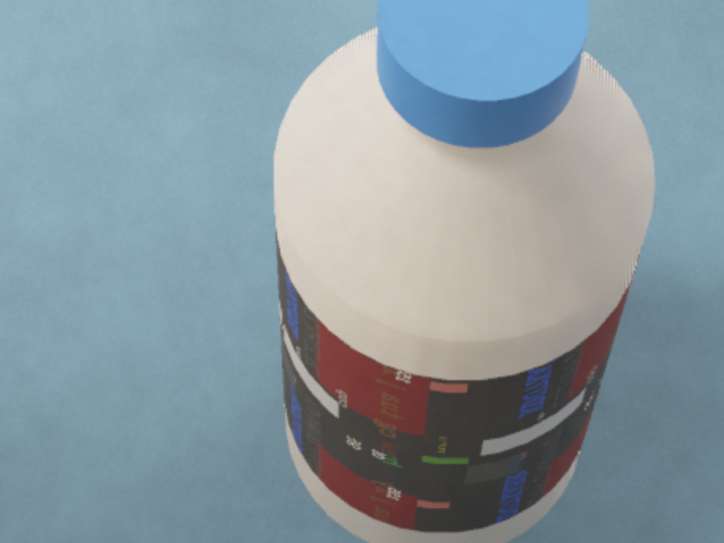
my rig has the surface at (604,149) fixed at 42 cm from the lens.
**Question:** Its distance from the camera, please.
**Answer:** 42 cm.

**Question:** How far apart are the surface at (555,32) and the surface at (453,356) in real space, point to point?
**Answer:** 8.1 cm.

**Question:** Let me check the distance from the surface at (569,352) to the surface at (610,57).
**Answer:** 20.1 cm.

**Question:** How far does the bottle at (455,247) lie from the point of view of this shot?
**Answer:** 41.1 cm.

